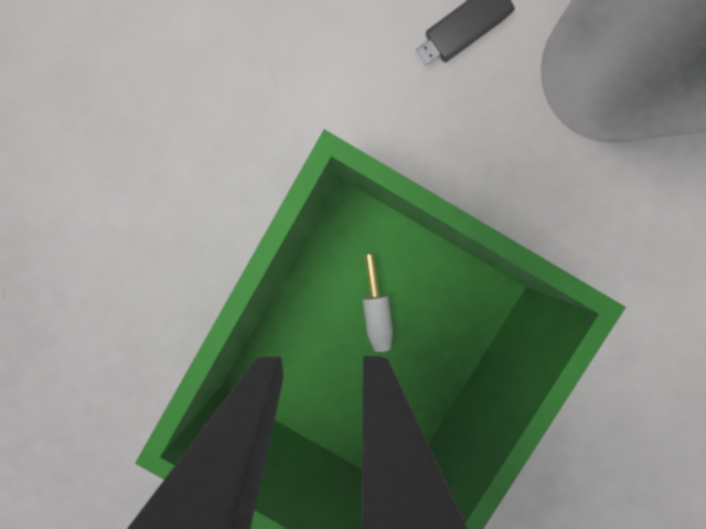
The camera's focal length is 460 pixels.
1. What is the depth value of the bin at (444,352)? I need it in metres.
About 0.194 m.
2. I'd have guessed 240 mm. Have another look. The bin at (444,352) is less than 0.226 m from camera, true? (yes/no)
Yes.
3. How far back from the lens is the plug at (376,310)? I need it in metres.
About 0.183 m.
